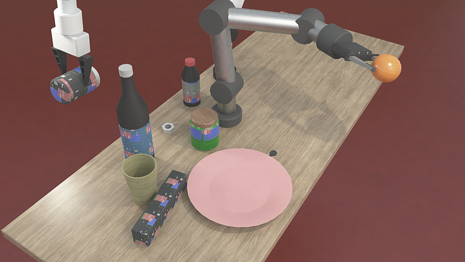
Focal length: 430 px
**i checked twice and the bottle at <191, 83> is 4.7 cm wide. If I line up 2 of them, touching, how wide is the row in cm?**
9.4 cm

